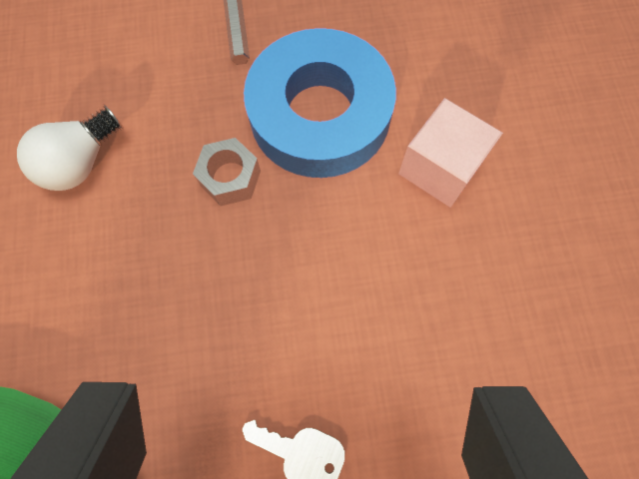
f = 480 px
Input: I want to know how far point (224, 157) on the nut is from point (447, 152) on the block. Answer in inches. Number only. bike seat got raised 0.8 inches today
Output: 4
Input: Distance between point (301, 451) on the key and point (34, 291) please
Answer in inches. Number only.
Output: 5.4
